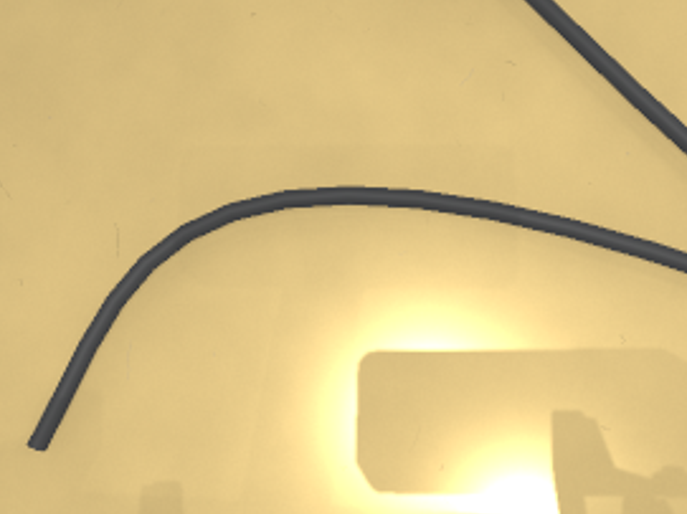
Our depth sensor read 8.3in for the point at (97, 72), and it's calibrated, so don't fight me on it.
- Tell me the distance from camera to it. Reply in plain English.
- The camera is 8.3in from the point at (97, 72).
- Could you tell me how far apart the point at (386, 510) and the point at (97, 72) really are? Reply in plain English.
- 6.2in
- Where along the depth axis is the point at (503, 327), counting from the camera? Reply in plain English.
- 6.6in from the camera.
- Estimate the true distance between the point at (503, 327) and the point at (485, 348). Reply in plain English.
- I get 0.3in.
